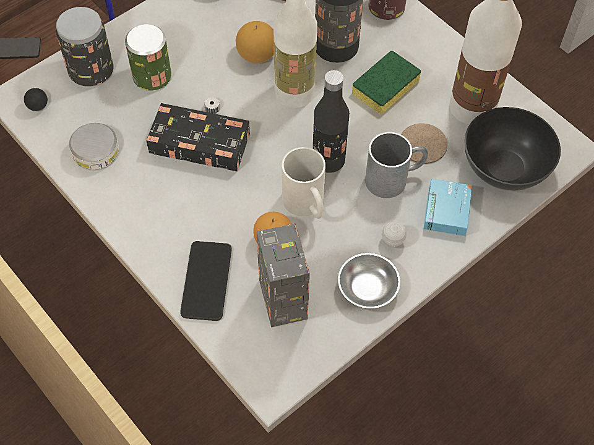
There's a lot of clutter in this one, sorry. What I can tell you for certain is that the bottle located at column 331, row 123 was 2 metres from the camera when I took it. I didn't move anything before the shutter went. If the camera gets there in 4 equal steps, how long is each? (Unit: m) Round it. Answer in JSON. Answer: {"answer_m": 0.5}
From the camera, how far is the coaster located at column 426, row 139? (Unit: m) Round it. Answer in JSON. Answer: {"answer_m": 2.2}
